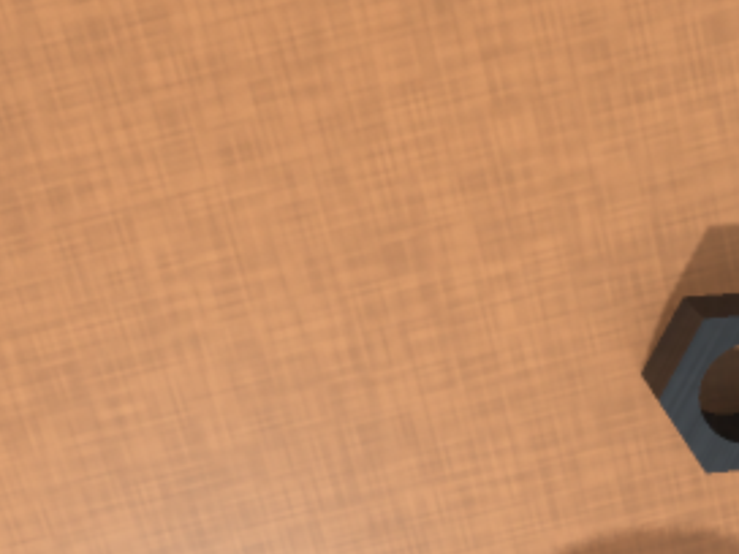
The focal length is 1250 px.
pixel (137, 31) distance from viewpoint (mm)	193
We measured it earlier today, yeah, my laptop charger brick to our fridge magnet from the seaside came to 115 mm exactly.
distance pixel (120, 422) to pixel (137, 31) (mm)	64
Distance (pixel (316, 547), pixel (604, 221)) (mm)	74
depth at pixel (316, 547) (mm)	213
